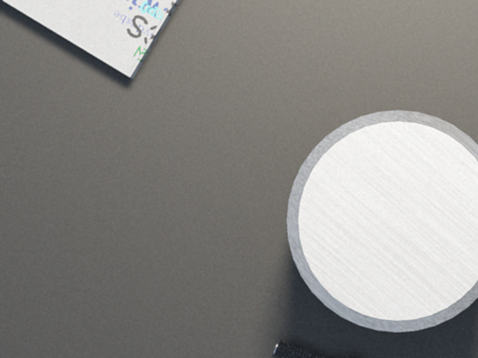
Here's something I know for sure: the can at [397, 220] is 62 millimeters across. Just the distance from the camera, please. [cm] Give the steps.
Real size: about 6.2 cm (as stated)
Endpoints: (319, 299), (475, 143)
Apparent size = sqrt((475 - 319)^2 + (299 - 143)^2) = 221 px
Focal length: about 2510 px
Depth = focal length * real size / apparent size = 2510 * 6.2 / 221 = 70.4 cm
